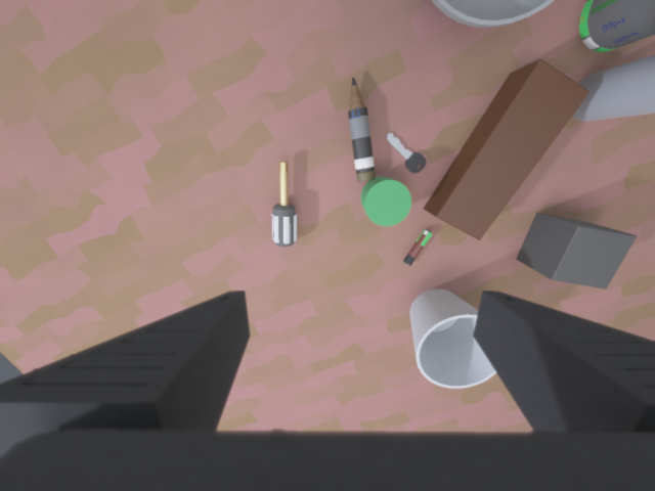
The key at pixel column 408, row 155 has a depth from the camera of 275 mm.
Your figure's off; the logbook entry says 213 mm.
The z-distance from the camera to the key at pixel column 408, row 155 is 213 mm.
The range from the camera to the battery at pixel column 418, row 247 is 232 mm.
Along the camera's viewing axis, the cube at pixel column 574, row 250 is 192 mm out.
